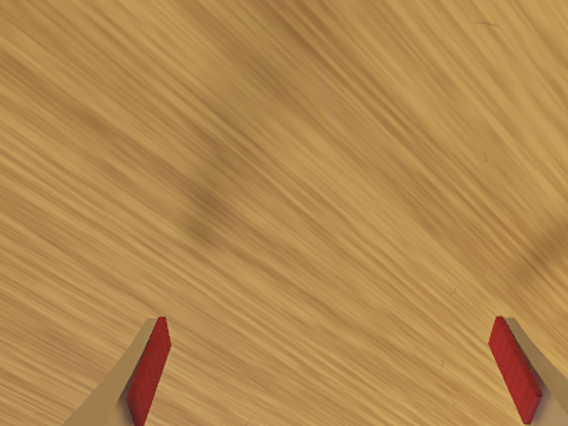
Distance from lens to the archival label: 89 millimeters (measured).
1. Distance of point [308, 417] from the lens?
155 millimeters.
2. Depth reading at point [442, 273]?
116 millimeters.
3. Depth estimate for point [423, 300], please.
122 millimeters.
